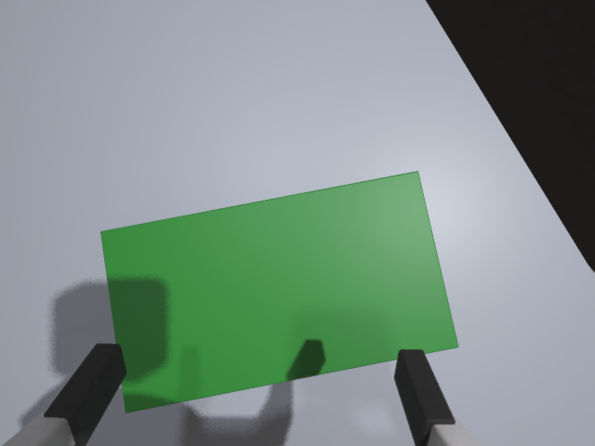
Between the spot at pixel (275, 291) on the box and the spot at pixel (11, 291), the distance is 15.8 cm.
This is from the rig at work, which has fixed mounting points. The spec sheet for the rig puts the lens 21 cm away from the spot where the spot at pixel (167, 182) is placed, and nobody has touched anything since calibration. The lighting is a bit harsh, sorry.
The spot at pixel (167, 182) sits 21 cm from the camera.
